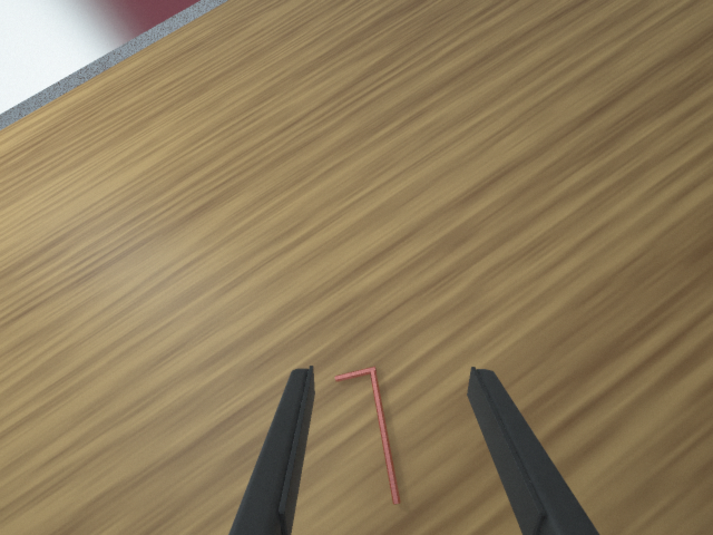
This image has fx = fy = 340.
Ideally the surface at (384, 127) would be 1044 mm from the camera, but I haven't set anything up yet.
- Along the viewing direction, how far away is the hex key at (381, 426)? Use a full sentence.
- The camera sees the hex key at (381, 426) at a depth of 155 mm.
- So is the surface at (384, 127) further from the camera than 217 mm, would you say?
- Yes.
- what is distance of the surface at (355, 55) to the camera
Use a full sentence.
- The surface at (355, 55) sits 341 mm from the camera.
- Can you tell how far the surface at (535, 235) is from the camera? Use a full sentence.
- In camera coordinates, the surface at (535, 235) has a depth of 187 mm.
